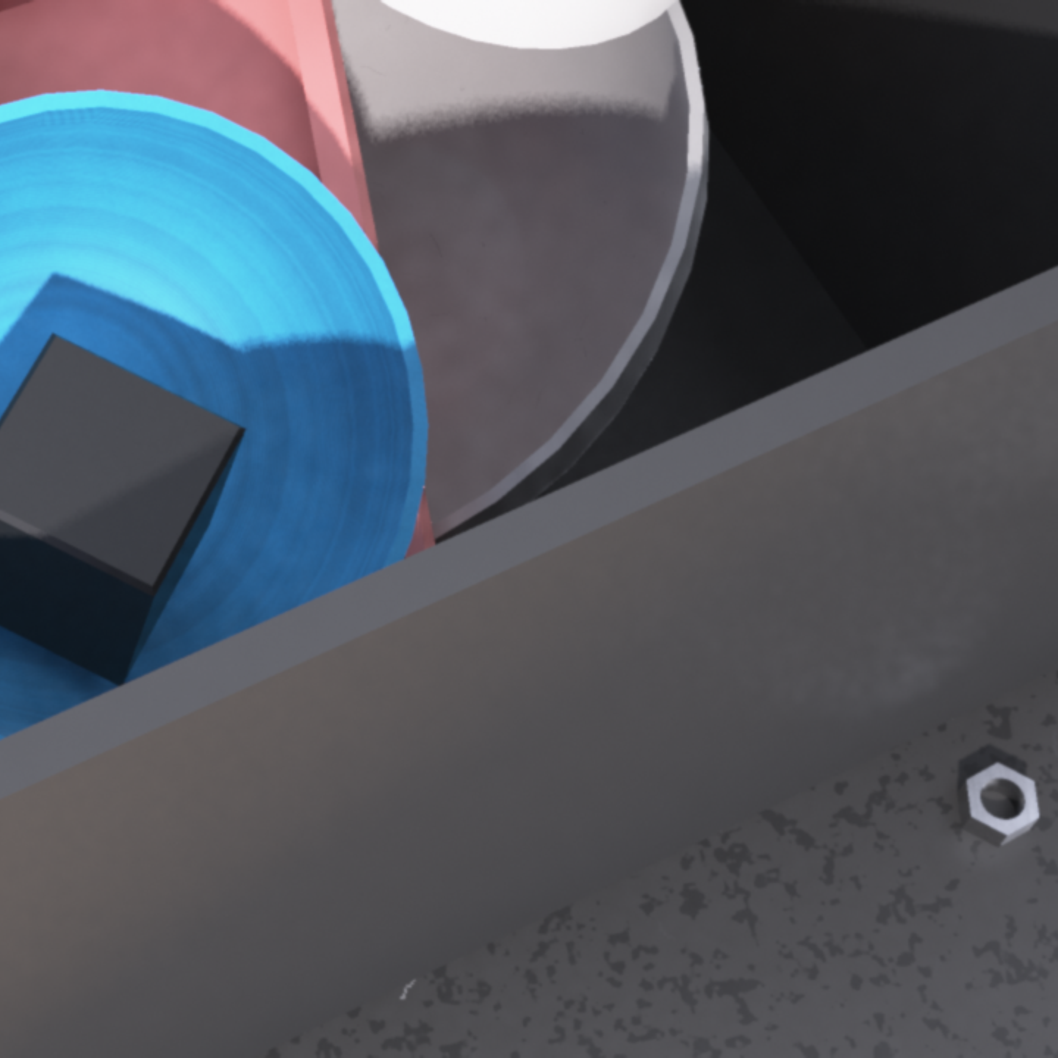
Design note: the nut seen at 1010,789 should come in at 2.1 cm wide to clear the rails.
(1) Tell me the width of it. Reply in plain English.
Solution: The true width of the nut seen at 1010,789 is 1.8 cm.
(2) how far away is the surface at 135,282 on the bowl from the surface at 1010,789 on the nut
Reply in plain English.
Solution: The segment joining the surface at 1010,789 on the nut and the surface at 135,282 on the bowl has a length of 25.6 cm.
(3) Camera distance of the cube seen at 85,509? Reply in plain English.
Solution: The depth of the cube seen at 85,509 is 49.2 cm.
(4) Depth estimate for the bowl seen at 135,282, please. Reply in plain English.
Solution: Measured from the camera, the bowl seen at 135,282 is 54.8 cm away.
